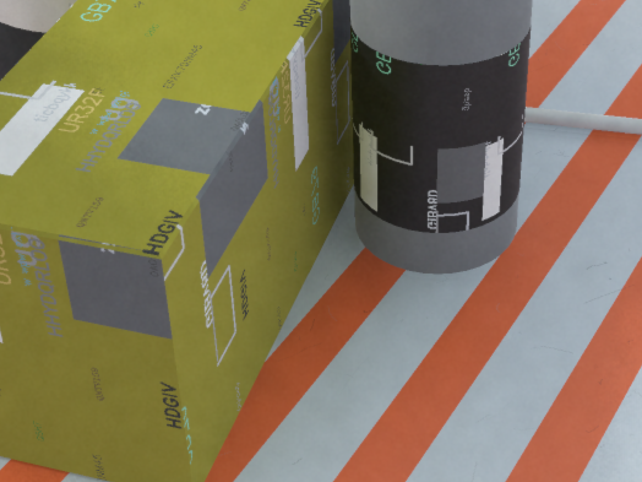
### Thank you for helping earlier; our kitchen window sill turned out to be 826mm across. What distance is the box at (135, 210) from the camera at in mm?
279mm

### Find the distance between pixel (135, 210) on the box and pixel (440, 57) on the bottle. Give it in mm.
93mm

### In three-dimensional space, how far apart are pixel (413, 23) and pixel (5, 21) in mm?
148mm

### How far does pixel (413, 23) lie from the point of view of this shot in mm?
324mm

